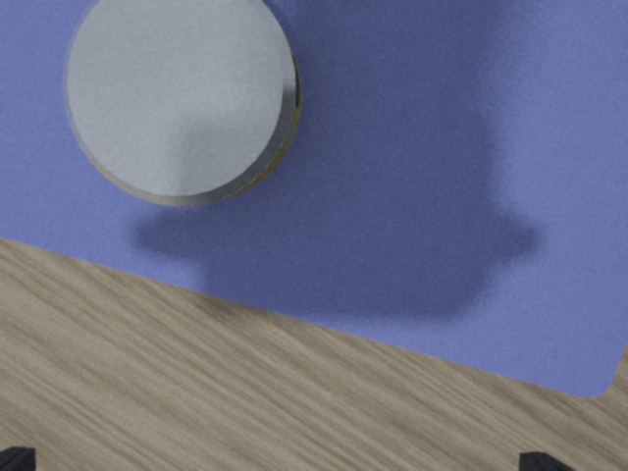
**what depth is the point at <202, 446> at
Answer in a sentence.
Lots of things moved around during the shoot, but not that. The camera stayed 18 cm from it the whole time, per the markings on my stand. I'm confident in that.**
That's 18 cm.

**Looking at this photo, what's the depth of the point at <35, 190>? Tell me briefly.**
17.3 cm from the camera.

